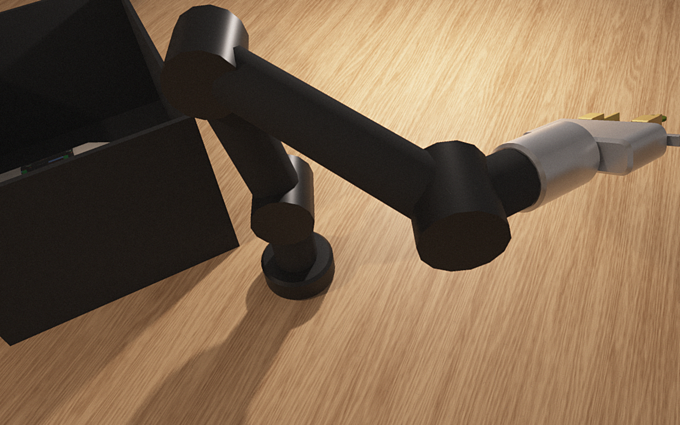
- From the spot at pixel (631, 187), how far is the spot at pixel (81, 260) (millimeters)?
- Measured point to point, the spot at pixel (631, 187) and the spot at pixel (81, 260) are 711 mm apart.
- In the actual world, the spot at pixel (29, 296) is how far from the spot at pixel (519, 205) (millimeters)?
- The distance from the spot at pixel (29, 296) to the spot at pixel (519, 205) is 550 mm.
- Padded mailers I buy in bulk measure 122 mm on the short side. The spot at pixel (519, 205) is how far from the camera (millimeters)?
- The depth of the spot at pixel (519, 205) is 440 mm.
